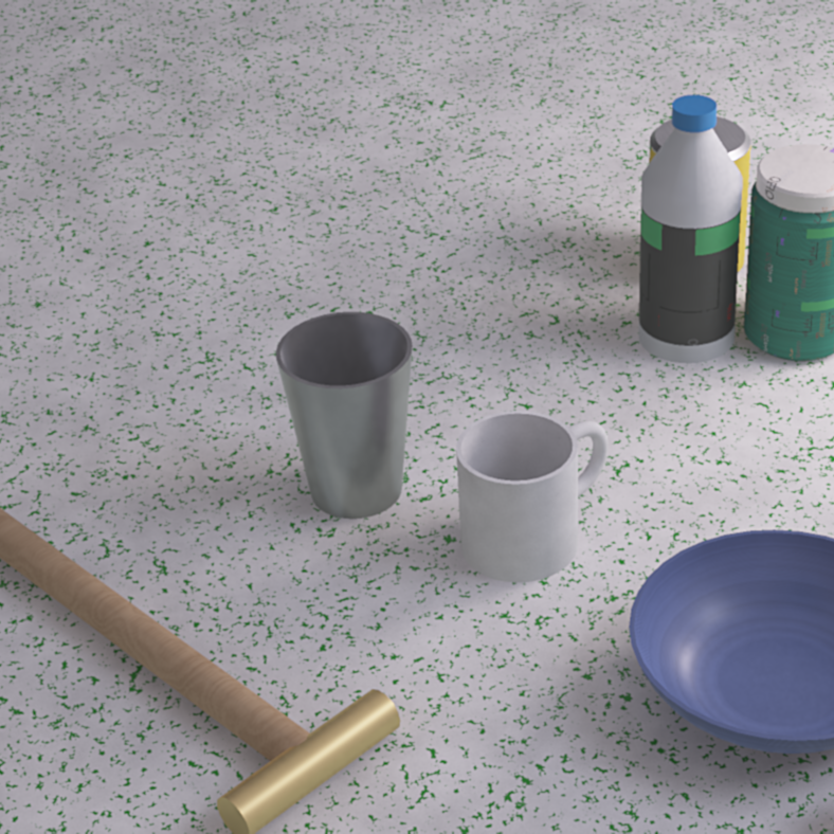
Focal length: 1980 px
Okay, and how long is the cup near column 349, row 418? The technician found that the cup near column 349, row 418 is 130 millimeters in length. The answer is 130 millimeters.
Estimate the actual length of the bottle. 193 millimeters end to end.
